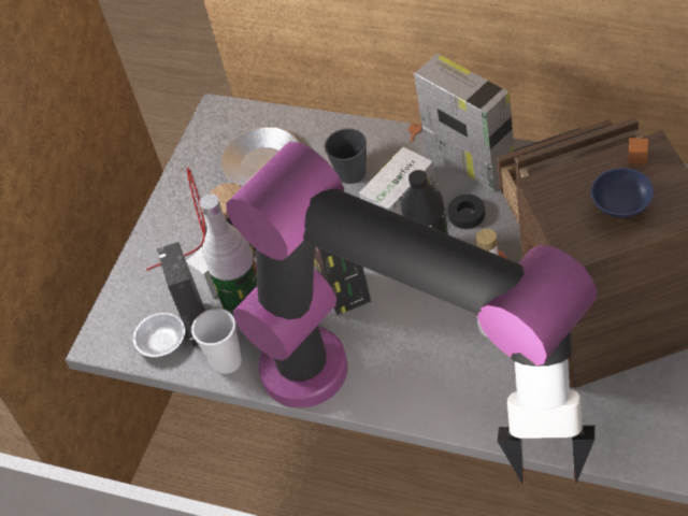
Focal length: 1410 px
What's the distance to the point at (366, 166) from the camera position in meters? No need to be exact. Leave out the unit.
2.5
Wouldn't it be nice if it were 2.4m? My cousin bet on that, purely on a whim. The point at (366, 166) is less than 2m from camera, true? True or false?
false
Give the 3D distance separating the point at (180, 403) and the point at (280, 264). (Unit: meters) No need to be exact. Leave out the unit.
1.4
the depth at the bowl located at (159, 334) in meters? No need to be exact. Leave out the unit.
2.4
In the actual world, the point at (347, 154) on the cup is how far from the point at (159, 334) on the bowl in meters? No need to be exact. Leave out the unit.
0.5
